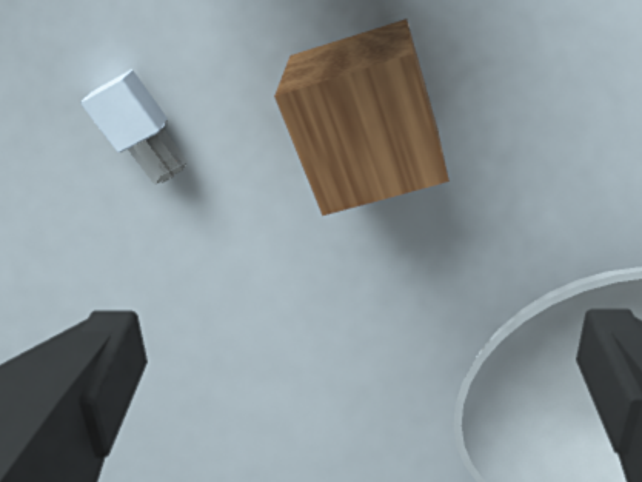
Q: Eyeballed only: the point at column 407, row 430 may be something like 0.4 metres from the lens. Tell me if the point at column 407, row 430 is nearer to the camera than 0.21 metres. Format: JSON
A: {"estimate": false}
